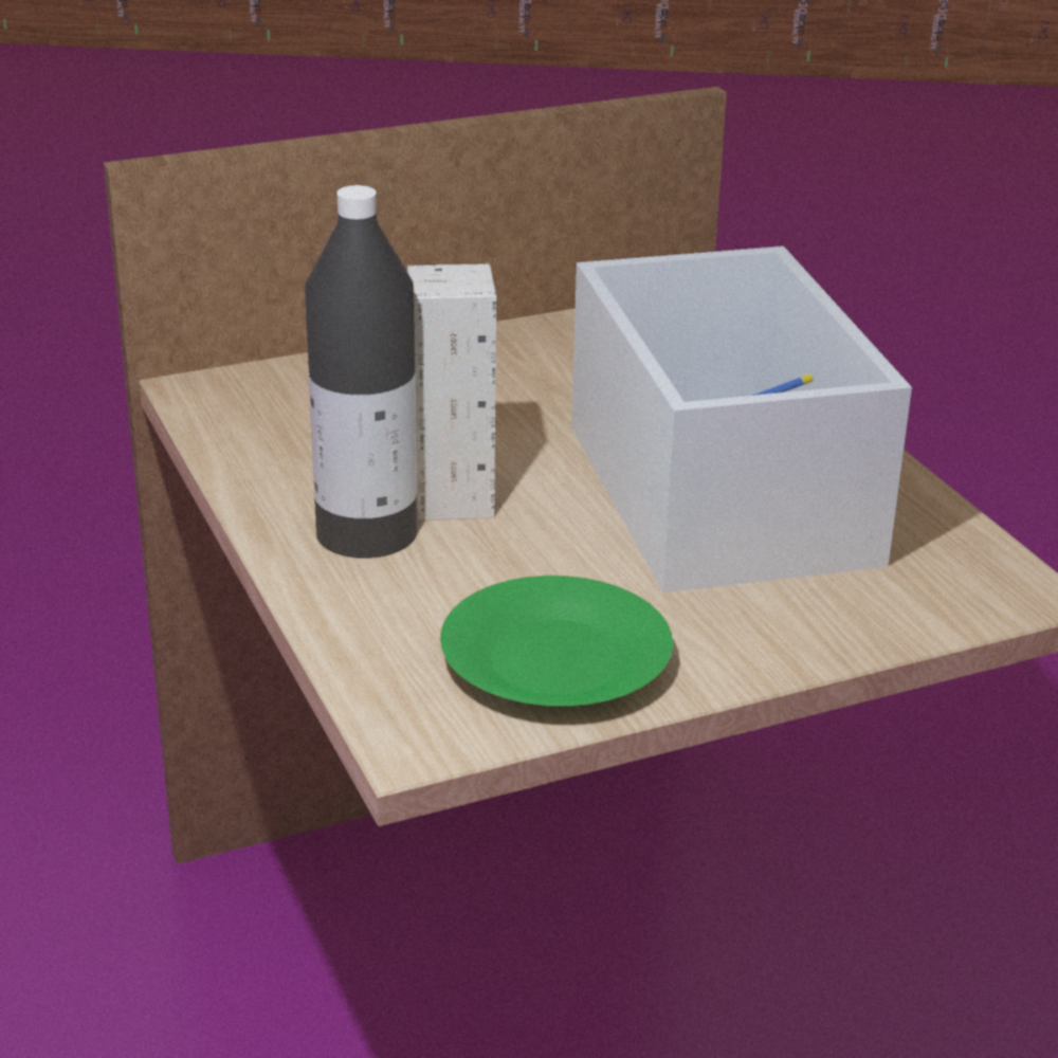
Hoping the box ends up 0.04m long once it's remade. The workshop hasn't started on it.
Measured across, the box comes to 0.07m.
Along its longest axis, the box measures 0.22m.
